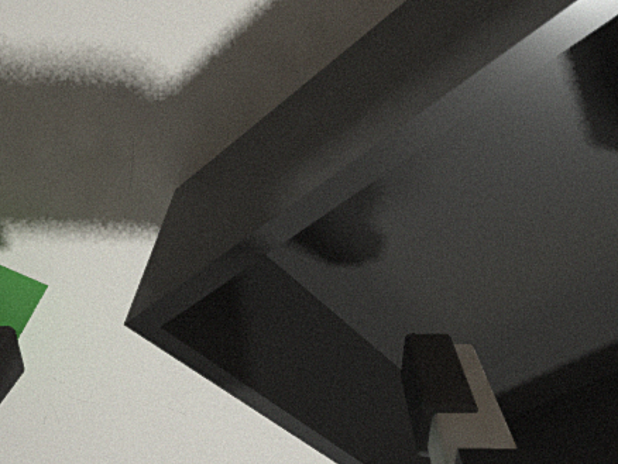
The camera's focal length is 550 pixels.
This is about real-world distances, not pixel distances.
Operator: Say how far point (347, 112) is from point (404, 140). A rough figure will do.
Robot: approx. 2 centimeters
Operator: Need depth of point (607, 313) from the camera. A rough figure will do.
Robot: approx. 15 centimeters
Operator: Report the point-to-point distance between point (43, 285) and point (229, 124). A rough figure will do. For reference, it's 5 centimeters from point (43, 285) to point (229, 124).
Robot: 5 centimeters
